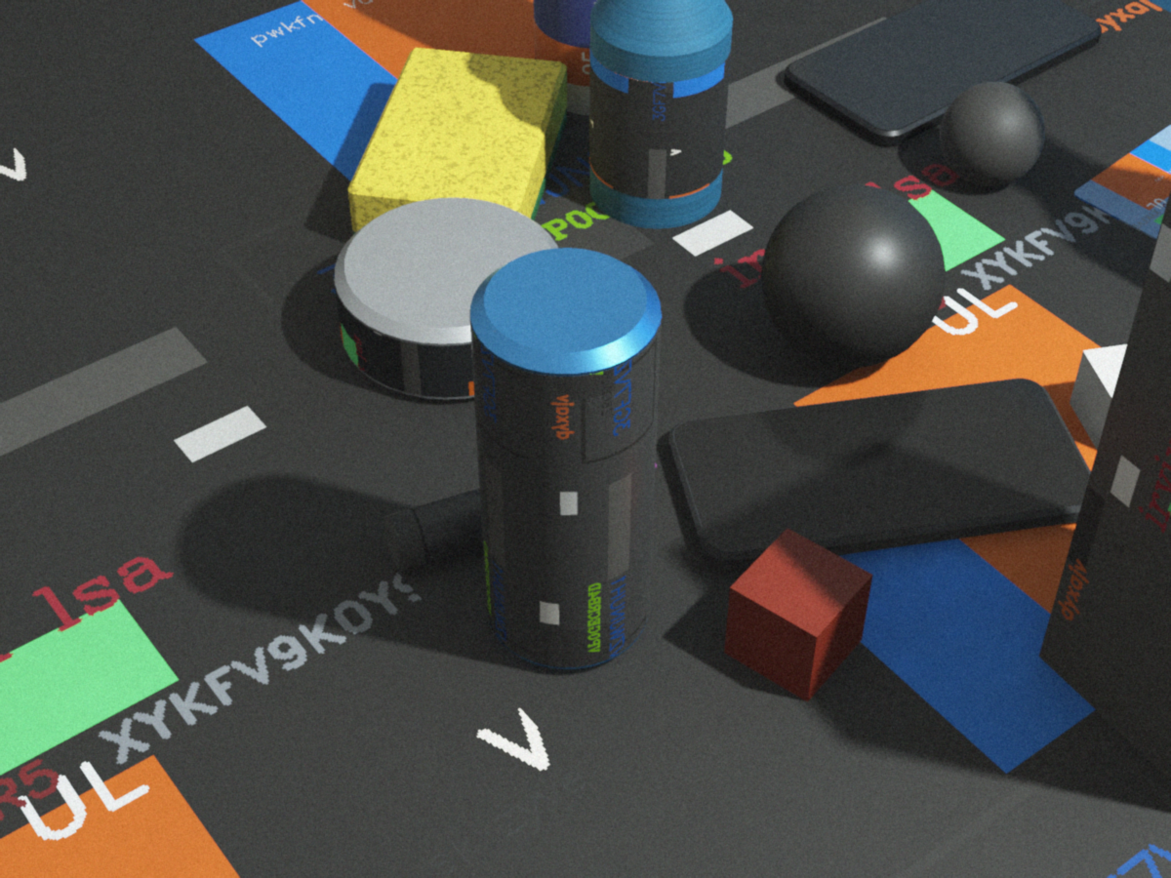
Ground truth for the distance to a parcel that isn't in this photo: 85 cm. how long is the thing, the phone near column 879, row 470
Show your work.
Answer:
Distance from the camera: about 62.2 cm
Edge pixels: (683, 498), (1077, 448)
Span in the image = sqrt((1077 - 683)^2 + (498 - 448)^2) = 397 px
Focal length: about 1790 px
Actual span = distance from the camera * span in the image / focal length = 62.2 * 397 / 1790 = 13.8 cm
